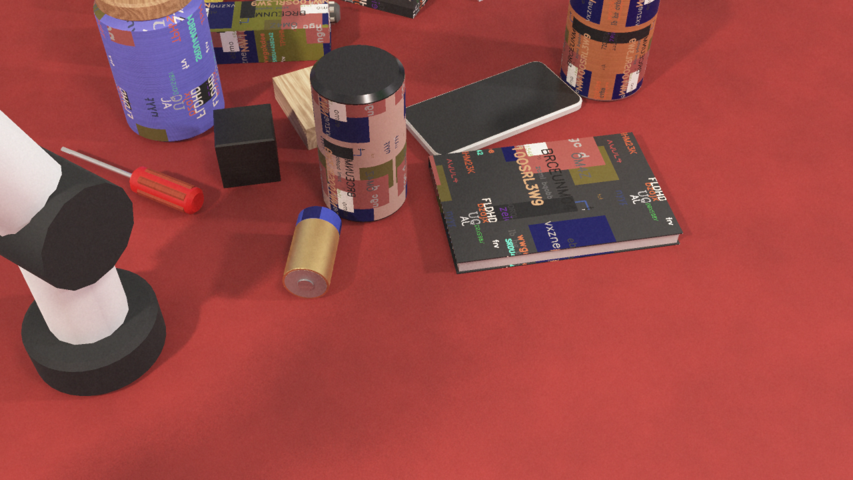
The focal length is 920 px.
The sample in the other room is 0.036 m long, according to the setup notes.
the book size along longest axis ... 0.173 m
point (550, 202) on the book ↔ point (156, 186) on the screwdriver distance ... 0.301 m
